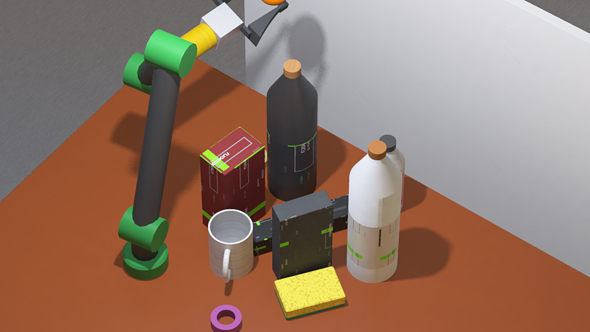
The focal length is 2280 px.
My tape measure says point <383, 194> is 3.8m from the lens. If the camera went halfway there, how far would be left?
1.9m
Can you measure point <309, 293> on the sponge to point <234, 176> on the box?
Approximately 0.24m
